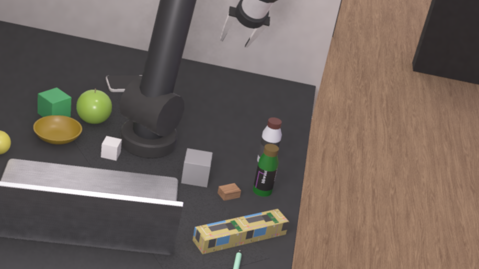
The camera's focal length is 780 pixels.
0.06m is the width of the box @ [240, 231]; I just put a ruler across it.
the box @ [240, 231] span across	0.06m
